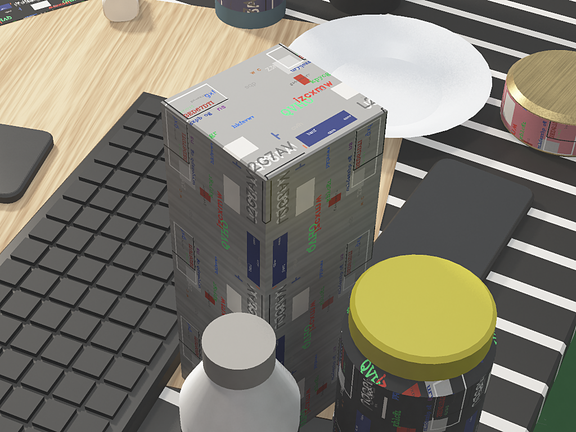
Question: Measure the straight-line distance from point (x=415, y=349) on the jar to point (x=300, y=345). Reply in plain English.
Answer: ~9 cm

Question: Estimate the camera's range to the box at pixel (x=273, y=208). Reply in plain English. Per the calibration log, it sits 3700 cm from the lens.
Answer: That 3700 cm doesn't fit this picture. I'd estimate 41.7 cm.

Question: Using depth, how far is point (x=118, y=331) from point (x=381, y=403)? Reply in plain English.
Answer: Somewhere around 18.6 cm.

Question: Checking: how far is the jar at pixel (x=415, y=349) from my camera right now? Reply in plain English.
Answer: About 41.7 cm.

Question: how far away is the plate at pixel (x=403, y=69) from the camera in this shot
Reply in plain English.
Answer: 77.4 cm or so.

